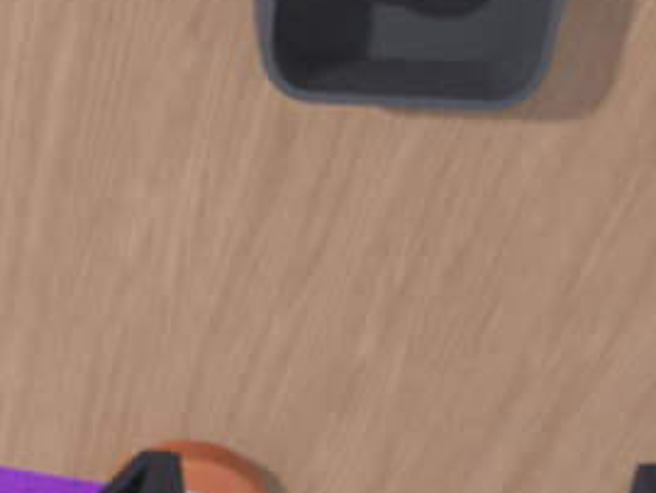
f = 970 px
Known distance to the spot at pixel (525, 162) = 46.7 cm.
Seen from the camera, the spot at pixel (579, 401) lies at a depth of 53.9 cm.
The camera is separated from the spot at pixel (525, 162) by 46.7 cm.
